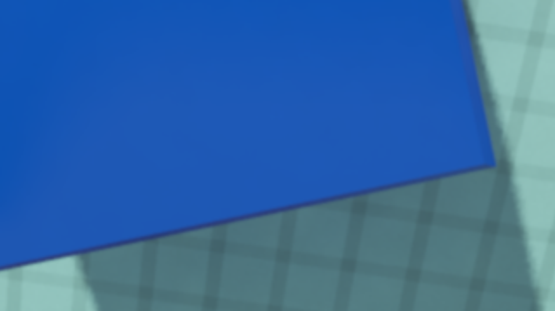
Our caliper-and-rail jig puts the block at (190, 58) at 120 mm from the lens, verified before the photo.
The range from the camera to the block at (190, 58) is 120 mm.
